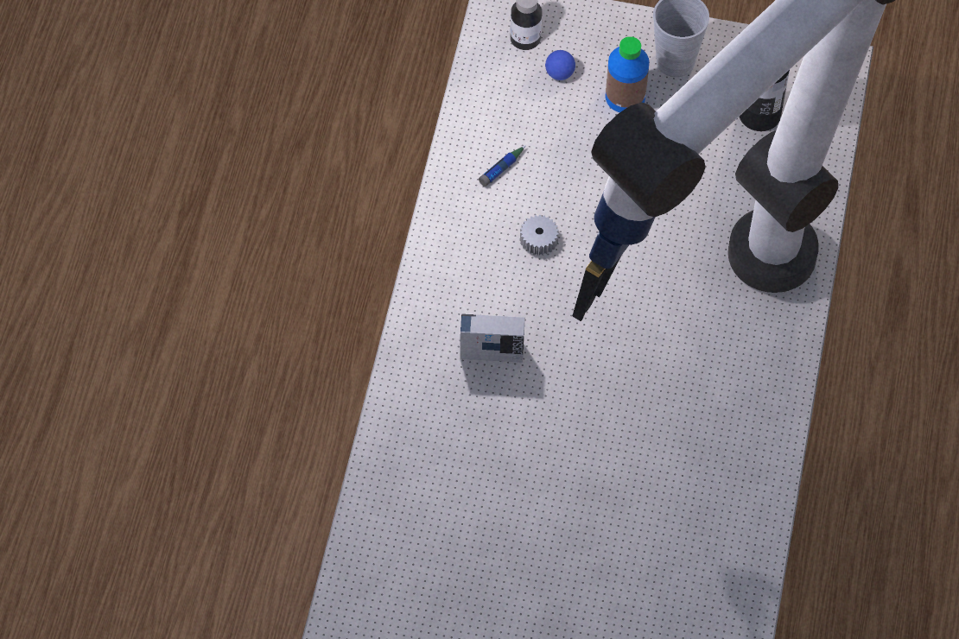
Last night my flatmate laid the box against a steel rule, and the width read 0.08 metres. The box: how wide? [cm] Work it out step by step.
Actual size = 8.0 cm, as given
There's nothing to calculate: the width is 8.0 cm.
